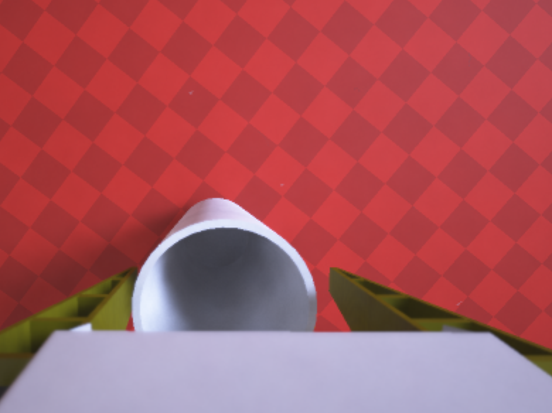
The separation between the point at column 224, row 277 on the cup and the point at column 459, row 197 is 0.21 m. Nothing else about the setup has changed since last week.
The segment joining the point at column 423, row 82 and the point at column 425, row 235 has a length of 0.128 m.
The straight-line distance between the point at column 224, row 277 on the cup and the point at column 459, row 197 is 0.21 m.
